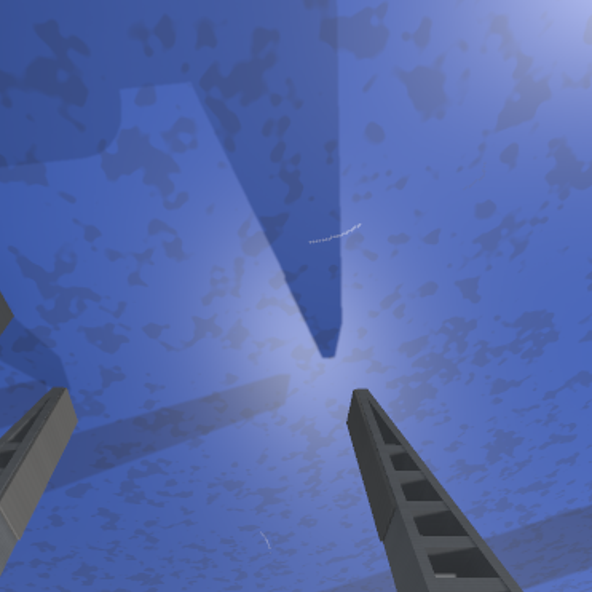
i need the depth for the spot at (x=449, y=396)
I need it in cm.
Roughly 14.4 cm.
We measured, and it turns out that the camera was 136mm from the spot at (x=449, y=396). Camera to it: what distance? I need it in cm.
13.6 cm.
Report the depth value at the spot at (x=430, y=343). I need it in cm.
Roughly 12 cm.
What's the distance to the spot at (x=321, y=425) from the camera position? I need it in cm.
Roughly 13.2 cm.
